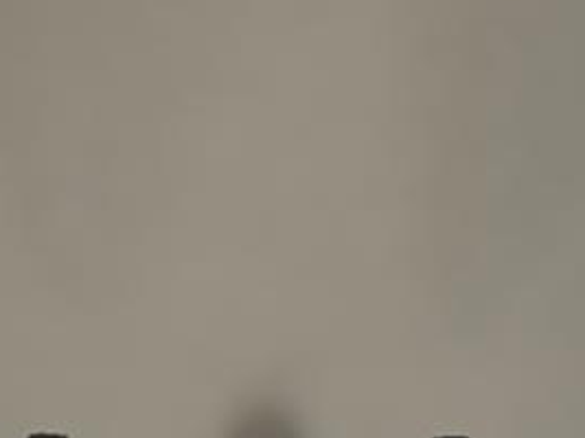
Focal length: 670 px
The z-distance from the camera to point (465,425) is 0.128m.
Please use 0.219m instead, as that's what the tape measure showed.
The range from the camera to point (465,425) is 0.219m.
